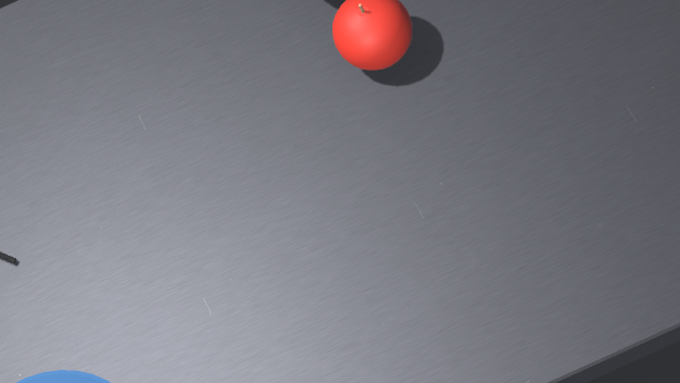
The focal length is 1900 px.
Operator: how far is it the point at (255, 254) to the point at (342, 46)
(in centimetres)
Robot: 18
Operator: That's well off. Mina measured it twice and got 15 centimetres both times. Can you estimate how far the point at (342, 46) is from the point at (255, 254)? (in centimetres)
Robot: 15
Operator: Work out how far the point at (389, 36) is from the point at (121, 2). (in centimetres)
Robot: 23
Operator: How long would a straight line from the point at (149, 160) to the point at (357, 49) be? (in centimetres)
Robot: 17
